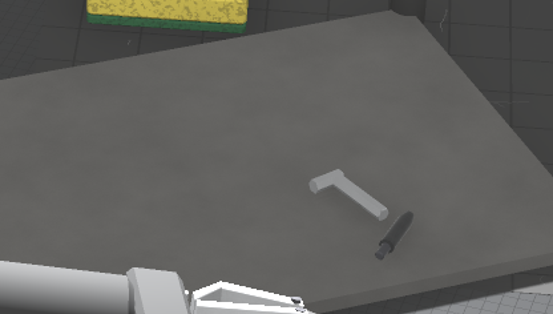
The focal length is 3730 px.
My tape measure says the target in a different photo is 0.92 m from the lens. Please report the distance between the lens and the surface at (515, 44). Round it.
2.3 m
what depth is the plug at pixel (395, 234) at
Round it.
2.1 m
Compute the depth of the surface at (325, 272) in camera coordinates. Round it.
2.1 m
